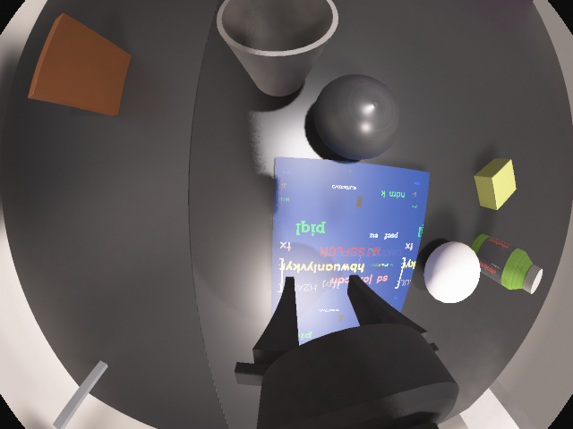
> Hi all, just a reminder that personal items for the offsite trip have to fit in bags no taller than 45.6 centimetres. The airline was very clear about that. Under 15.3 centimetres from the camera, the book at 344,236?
No
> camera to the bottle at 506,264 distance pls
Looks like 13.9 centimetres.
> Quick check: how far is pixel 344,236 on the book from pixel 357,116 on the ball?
About 10.8 centimetres apart.
